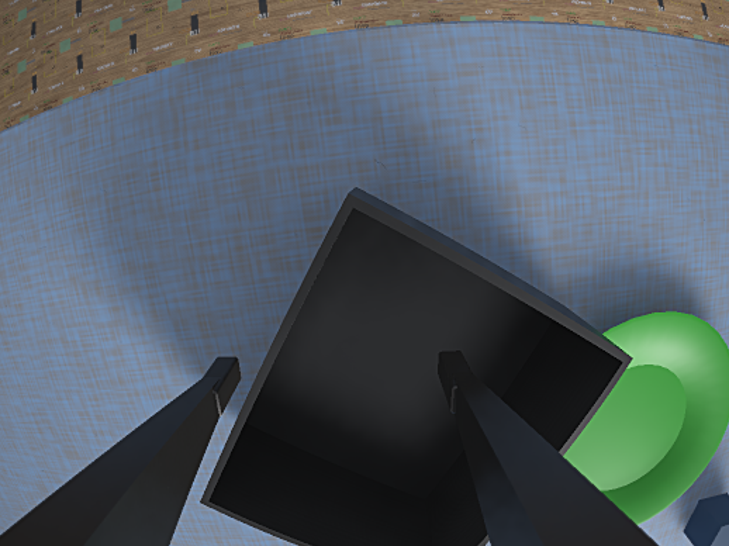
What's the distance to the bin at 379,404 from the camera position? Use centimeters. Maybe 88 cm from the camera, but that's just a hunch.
23.2 cm
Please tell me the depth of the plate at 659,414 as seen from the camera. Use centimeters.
23.3 cm
